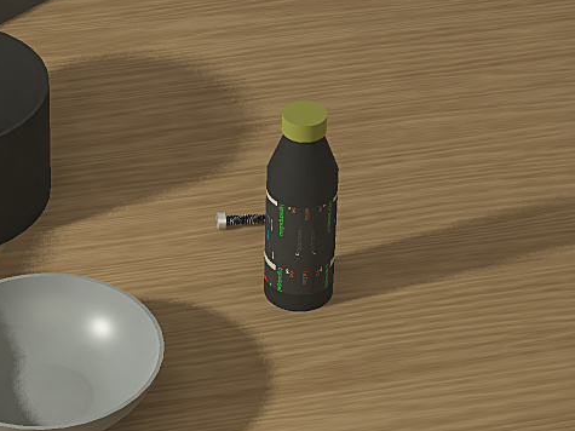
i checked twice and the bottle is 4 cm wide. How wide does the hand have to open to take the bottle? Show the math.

Real span ≈ 4.0 cm (as stated)
So the width is 4.0 cm.
